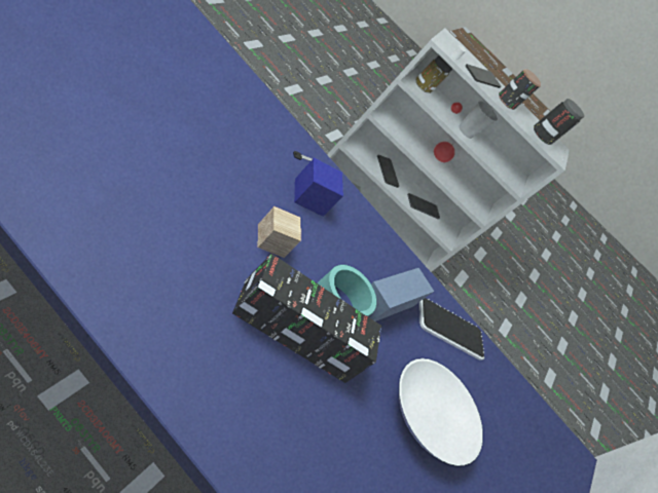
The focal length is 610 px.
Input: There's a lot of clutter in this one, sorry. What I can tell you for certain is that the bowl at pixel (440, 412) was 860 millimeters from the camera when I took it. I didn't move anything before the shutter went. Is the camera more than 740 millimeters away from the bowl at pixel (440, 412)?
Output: Yep.
